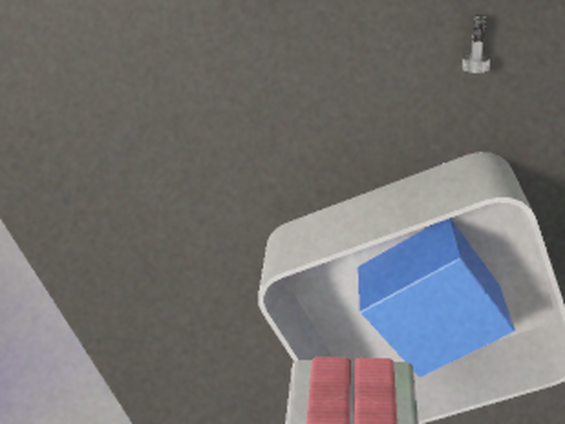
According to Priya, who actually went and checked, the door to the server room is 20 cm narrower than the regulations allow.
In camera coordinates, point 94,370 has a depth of 164 cm.
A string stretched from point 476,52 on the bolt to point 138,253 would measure 23 cm.
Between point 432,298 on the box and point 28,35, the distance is 25 cm.
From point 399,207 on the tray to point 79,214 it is 19 cm.
